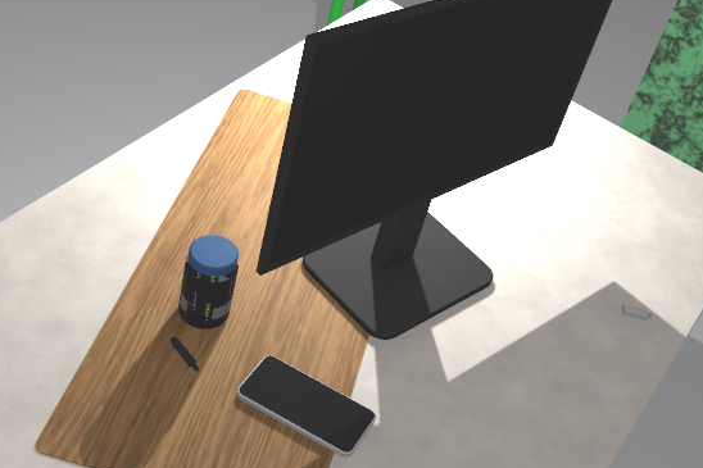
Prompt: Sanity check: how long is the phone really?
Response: 0.15 meters

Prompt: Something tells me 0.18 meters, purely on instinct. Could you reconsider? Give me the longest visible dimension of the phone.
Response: 0.15 meters

